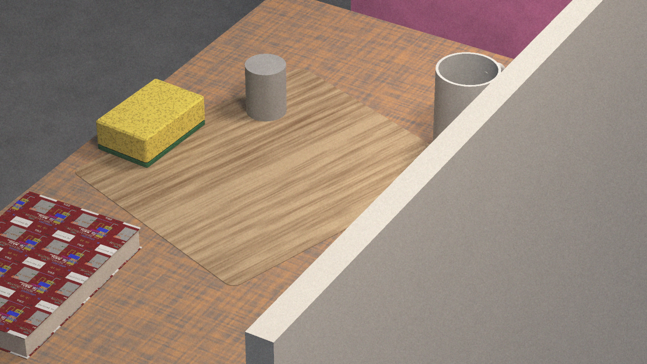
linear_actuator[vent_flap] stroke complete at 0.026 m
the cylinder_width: 0.05 m.
